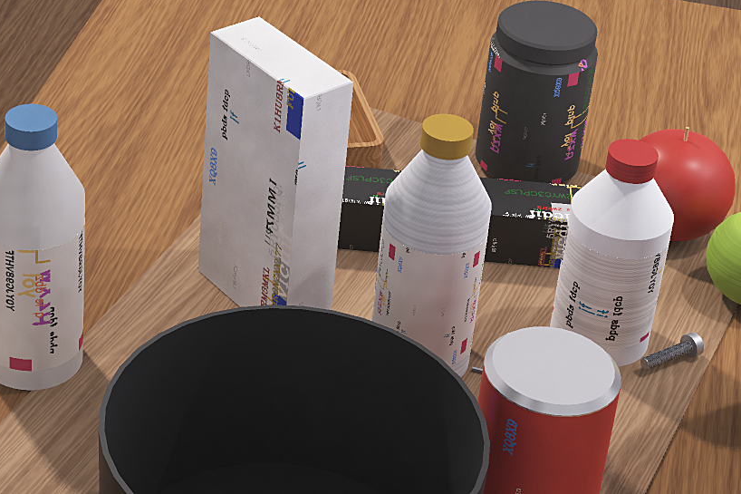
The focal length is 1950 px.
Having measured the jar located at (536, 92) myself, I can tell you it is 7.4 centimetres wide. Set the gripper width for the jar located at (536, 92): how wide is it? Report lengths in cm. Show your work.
Actual size ≈ 7.4 cm, as given
Answer: 7.4 cm
